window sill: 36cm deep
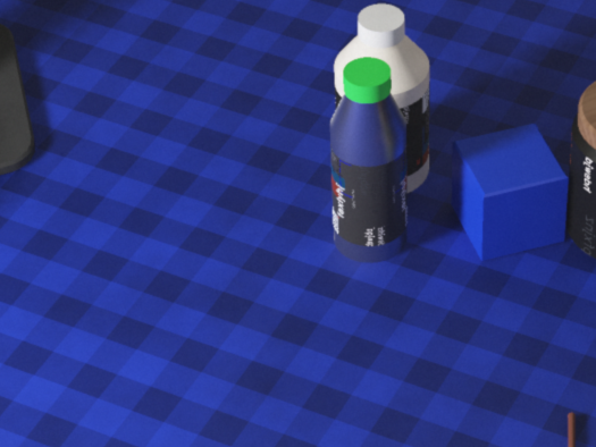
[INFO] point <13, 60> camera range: 159cm
